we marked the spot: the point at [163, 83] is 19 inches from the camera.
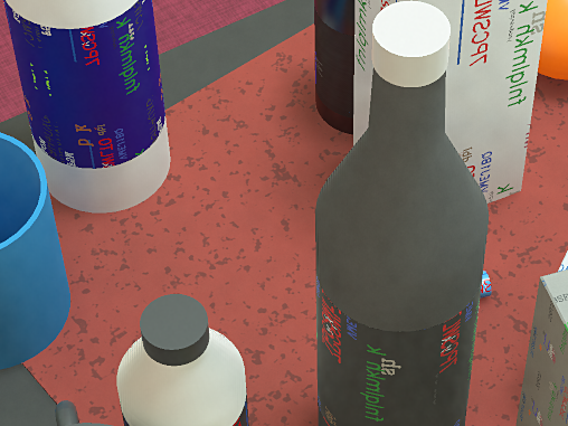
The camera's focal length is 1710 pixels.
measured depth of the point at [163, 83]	19 inches
